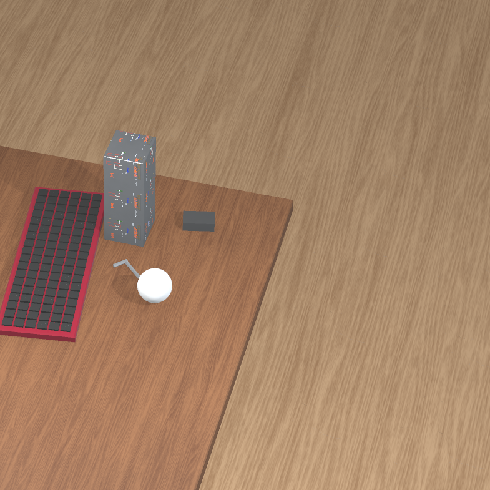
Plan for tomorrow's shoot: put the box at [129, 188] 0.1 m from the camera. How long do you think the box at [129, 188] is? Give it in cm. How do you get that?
Distance from the camera ≈ 294.9 cm
Opposite edges: (128, 243), (130, 132)
Span in the image = sqrt((130 - 128)^2 + (243 - 132)^2) = 111 px
Focal length ≈ 1760 px
Physical span = distance from the camera * span in the image / focal length = 294.9 * 111 / 1760 = 18.6 cm
